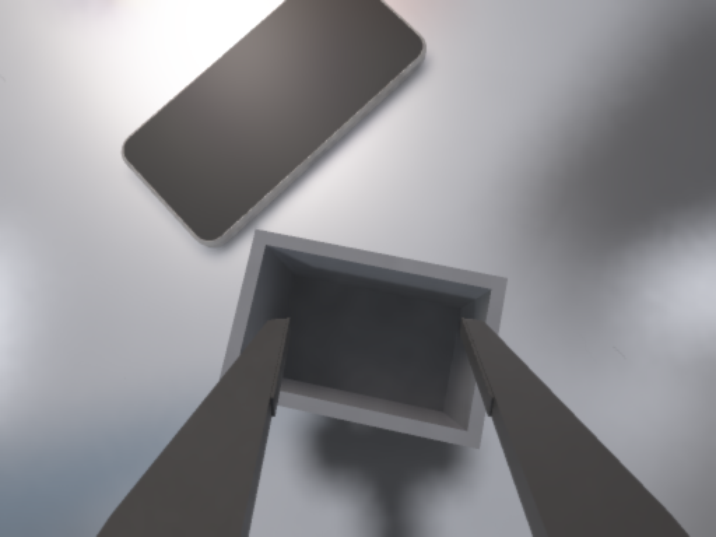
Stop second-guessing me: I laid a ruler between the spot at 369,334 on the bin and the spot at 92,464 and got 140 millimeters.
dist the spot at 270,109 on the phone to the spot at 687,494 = 258 millimeters.
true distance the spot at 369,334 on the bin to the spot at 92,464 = 140 millimeters.
